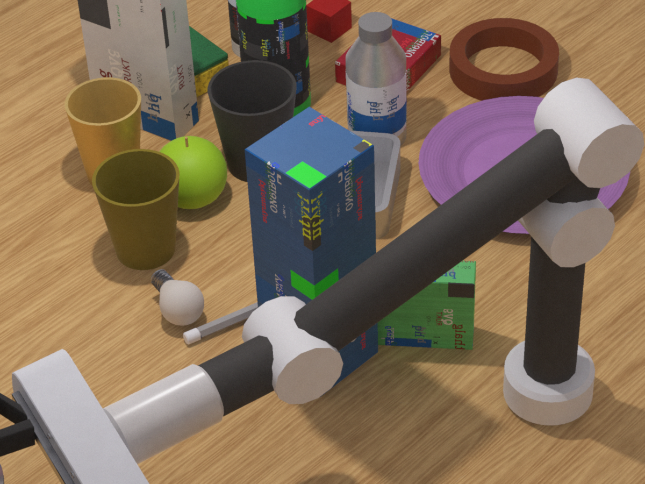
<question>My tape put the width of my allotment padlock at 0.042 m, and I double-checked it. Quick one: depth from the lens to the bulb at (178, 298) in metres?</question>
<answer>1.5</answer>
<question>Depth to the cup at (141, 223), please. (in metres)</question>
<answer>1.52</answer>
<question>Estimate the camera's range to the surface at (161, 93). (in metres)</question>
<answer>1.66</answer>
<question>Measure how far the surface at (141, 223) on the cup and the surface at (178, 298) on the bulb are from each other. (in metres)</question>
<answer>0.08</answer>
